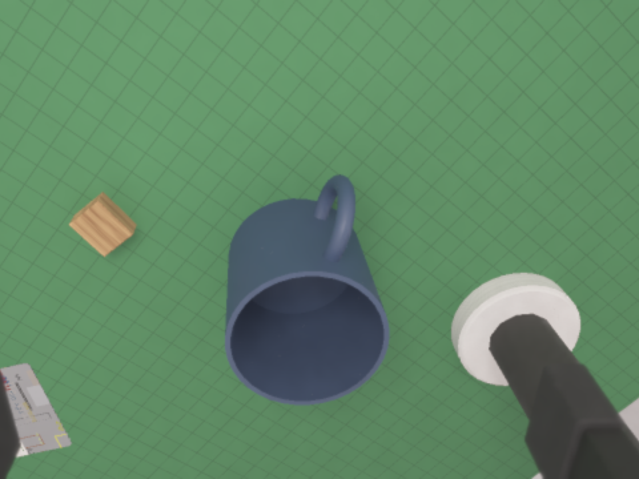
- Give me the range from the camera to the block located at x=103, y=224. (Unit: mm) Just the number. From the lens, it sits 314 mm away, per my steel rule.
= 314
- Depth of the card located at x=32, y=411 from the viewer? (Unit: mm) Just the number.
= 382
